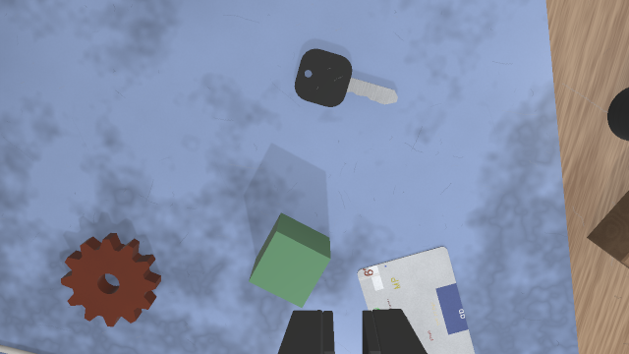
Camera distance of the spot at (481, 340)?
12.2 in
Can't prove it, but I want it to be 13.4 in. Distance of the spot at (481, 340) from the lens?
12.2 in
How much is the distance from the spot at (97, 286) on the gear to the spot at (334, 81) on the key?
7 in
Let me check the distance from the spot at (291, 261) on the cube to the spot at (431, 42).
5.4 in
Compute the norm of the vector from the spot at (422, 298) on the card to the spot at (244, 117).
5.8 in
